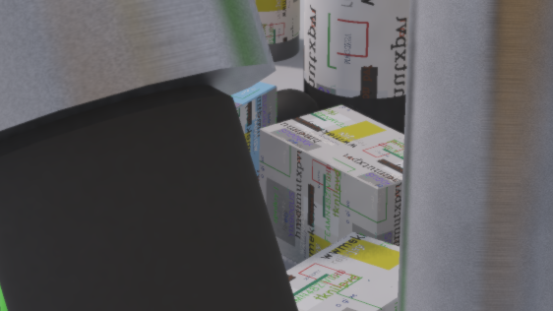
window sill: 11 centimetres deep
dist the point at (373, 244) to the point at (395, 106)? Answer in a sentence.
The vector from the point at (373, 244) to the point at (395, 106) has a length of 31 centimetres.

